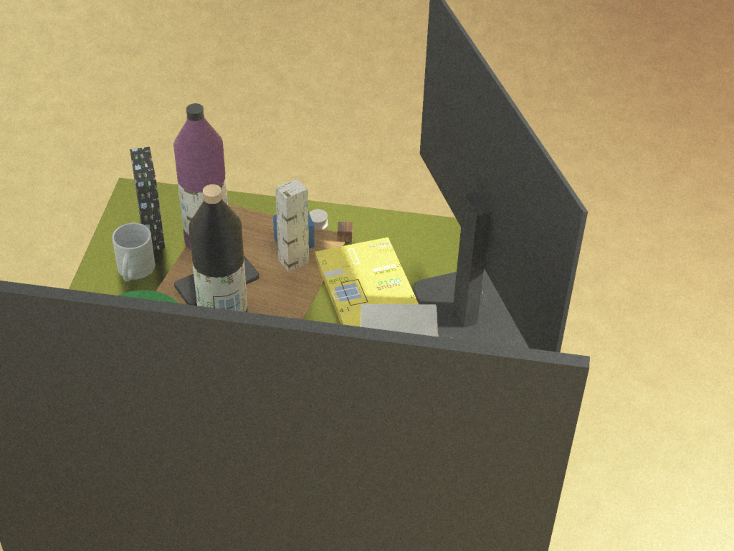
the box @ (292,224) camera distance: 225 cm
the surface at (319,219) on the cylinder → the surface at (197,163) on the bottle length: 30 cm
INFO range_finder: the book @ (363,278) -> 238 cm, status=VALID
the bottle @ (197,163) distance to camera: 228 cm
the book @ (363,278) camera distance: 238 cm
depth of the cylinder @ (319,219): 249 cm
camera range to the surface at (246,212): 253 cm
